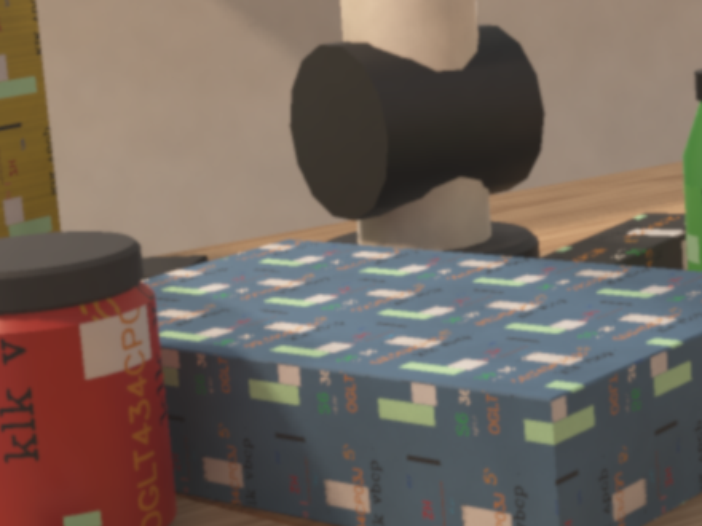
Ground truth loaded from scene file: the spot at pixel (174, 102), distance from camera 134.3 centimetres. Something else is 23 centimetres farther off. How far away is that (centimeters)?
157.3
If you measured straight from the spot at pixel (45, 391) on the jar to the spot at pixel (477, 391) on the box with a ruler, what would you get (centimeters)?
13.7
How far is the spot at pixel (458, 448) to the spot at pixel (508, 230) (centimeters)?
38
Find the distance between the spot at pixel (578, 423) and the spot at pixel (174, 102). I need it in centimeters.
80.6
